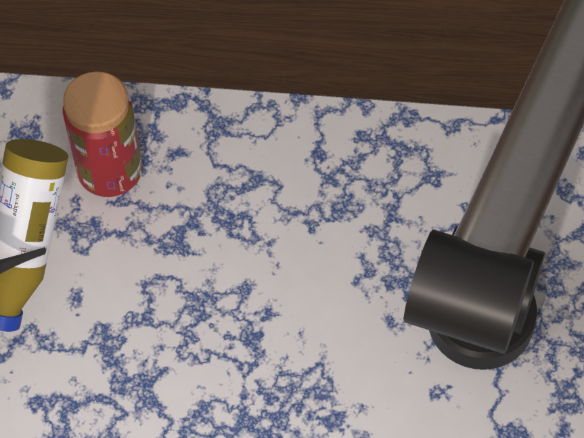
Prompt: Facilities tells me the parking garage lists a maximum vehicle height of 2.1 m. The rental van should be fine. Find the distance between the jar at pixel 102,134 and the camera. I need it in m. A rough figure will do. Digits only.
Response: 1.7

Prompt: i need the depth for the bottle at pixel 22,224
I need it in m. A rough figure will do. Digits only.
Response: 1.5

